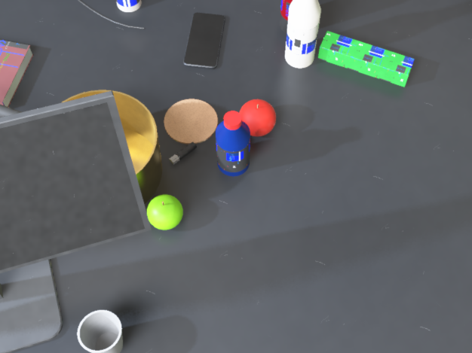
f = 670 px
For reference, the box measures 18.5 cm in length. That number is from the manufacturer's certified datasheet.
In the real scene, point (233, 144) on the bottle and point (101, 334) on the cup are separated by 38 cm, point to point.
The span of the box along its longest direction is 18.5 cm.
